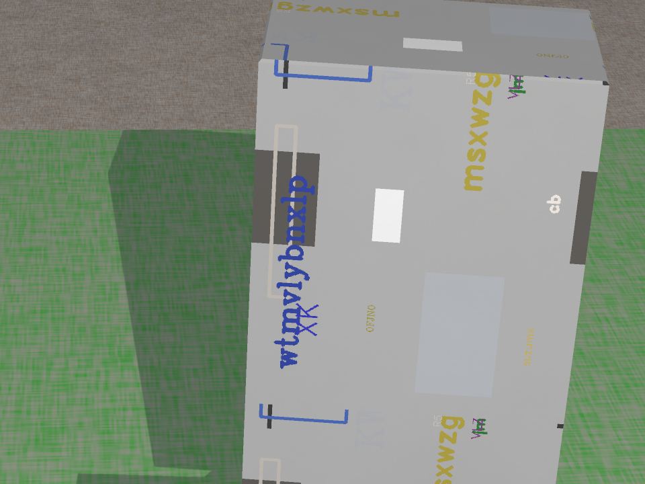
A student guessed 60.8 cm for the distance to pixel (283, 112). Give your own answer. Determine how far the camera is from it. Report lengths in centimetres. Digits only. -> 51.9
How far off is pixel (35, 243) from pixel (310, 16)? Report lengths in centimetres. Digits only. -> 61.6
